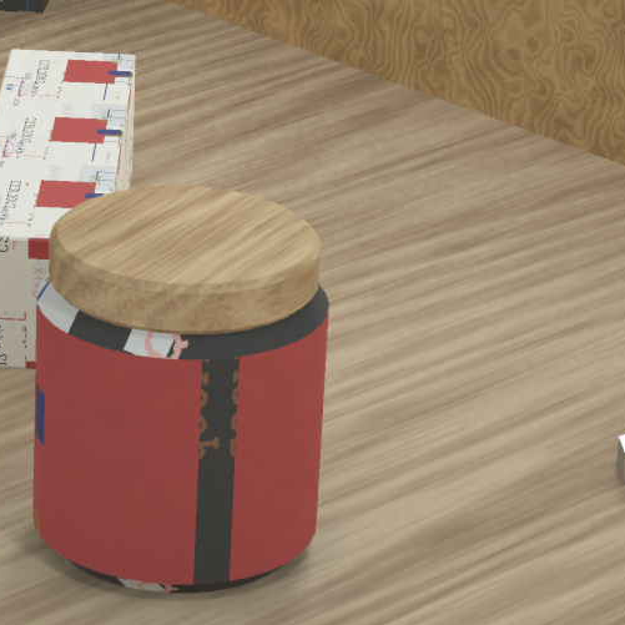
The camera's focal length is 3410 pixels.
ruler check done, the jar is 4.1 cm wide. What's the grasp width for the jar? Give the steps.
True size = 4.1 cm (given)
So the width is 4.1 cm.
